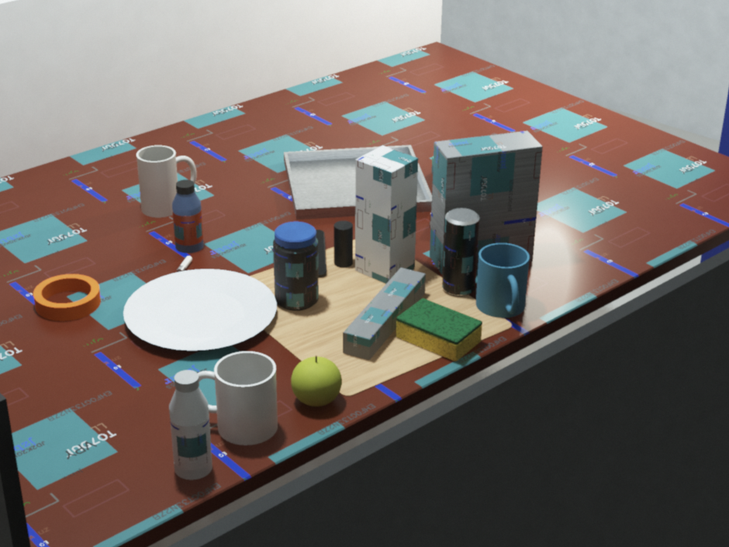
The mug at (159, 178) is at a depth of 2.22 metres.
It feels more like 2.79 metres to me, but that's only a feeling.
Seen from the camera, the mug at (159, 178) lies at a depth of 2.22 metres.
